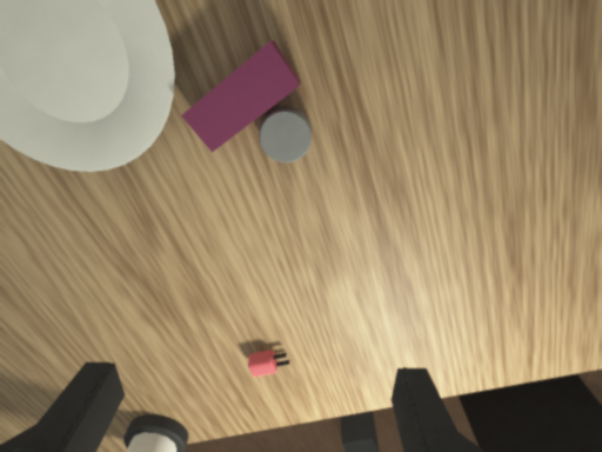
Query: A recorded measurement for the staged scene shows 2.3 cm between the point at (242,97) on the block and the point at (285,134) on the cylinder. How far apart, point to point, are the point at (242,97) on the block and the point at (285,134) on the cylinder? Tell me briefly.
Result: It's 2.3 cm.
